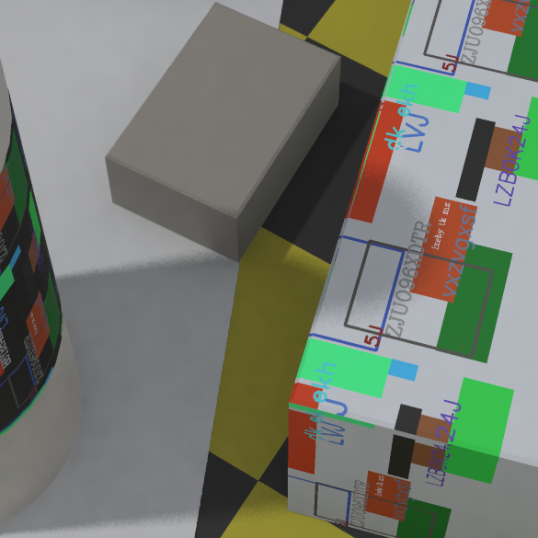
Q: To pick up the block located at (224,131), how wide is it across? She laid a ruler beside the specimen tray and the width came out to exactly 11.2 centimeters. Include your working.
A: Distance ≈ 39.2 cm
Edges: (156, 85), (294, 172)
Apparent size = √((294 − 156)² + (172 − 85)²) = 163 px
Focal length ≈ 1620 px
True size = distance × apparent size / focal length = 39.2 × 163 / 1620 = 3.9 cm
